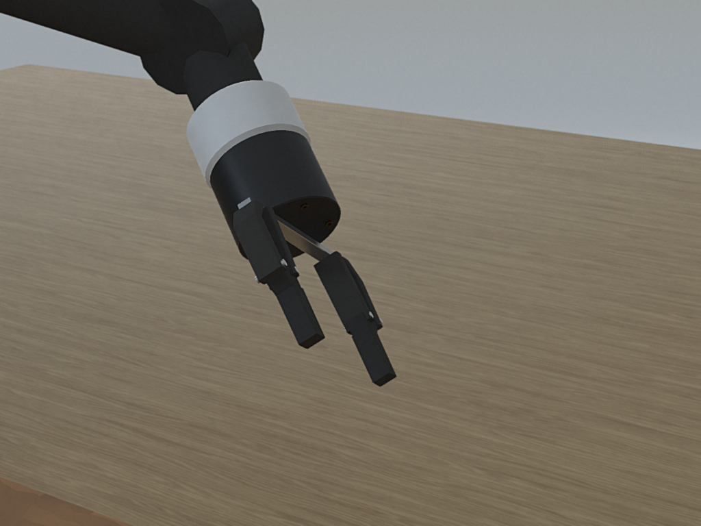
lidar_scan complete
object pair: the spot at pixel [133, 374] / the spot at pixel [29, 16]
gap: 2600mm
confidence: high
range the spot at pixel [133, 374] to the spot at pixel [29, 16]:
2600mm
